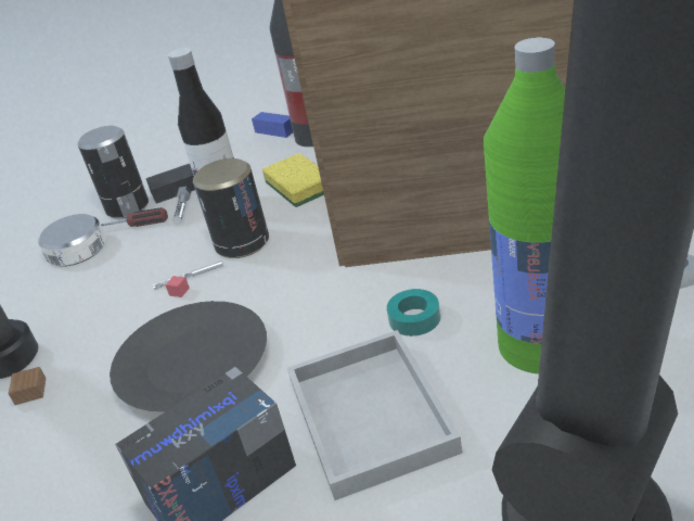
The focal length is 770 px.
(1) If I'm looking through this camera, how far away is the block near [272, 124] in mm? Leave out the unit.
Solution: 1254
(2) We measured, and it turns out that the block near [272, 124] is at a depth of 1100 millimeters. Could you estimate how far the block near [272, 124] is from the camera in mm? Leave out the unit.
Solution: 1100
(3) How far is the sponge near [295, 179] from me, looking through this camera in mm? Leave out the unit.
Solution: 951
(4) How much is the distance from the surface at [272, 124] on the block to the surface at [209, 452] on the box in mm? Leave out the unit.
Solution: 646
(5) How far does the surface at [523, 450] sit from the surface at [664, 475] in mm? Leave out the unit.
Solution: 177
